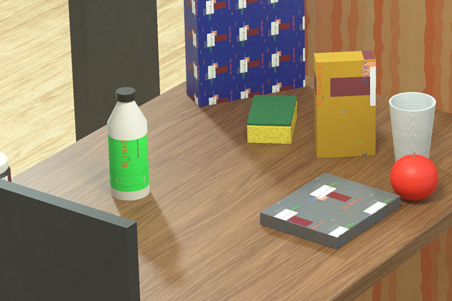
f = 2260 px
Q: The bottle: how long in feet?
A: Roughly 0.6 feet.
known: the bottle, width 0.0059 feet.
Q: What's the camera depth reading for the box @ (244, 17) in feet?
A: I'd say 12.6 feet.
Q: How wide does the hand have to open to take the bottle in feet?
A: About 0.2 feet, going by the photo. Is 0.0059 feet a typo?
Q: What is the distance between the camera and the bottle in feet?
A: Depth: 11.5 feet.
